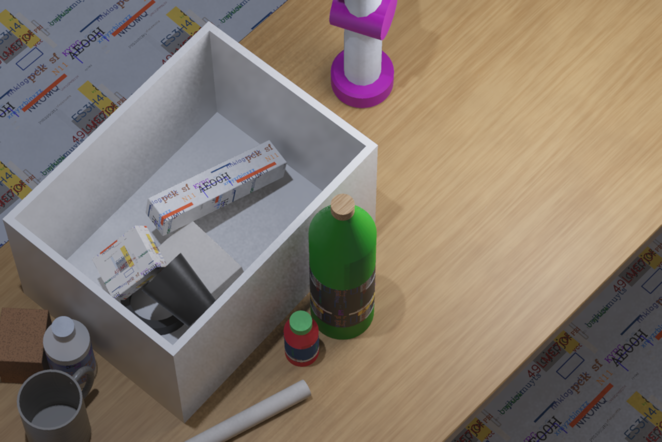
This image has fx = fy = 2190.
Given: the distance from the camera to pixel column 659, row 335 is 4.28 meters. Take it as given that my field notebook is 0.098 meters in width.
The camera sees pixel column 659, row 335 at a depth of 4.28 meters.
